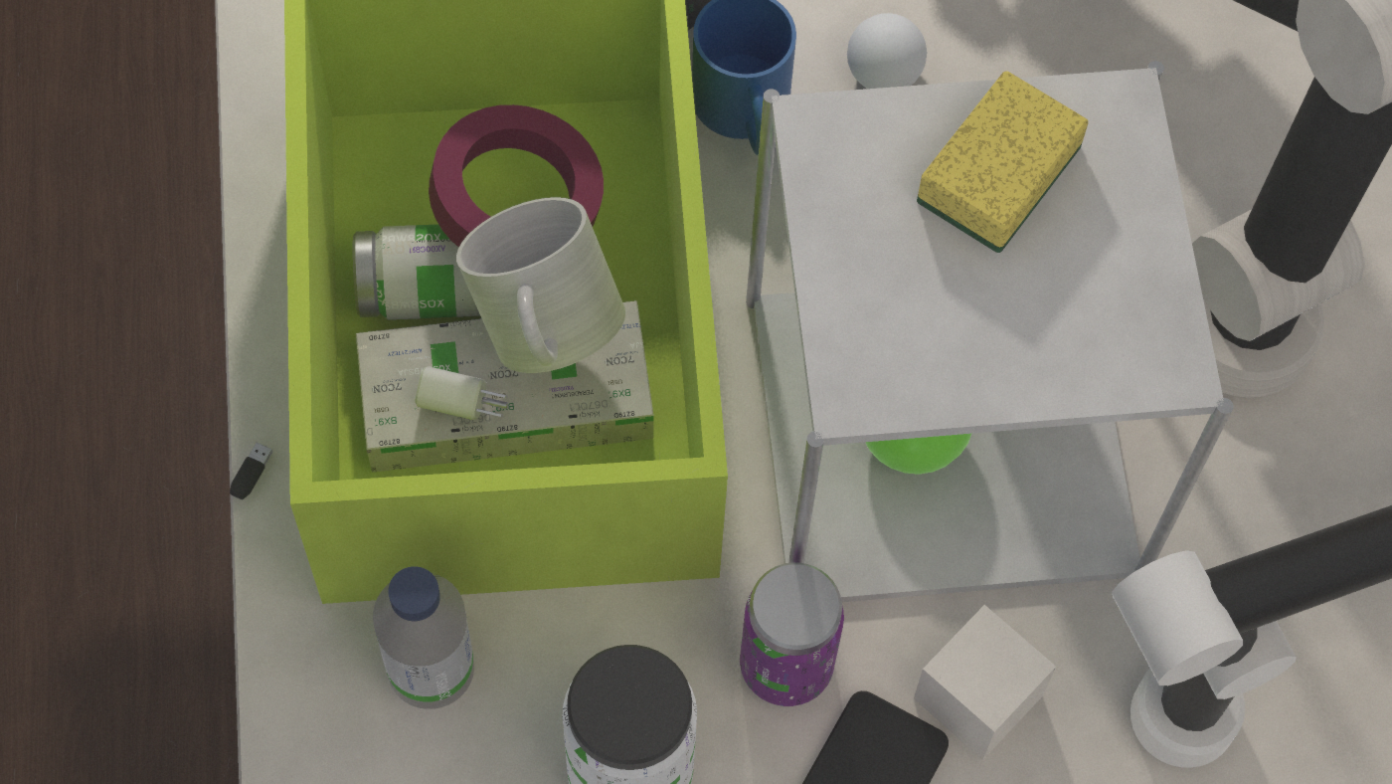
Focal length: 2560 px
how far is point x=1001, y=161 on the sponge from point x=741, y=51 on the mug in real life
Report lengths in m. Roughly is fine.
0.4 m.

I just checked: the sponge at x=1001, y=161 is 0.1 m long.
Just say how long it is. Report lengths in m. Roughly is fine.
0.1 m.

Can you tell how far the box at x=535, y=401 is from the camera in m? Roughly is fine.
1.8 m.

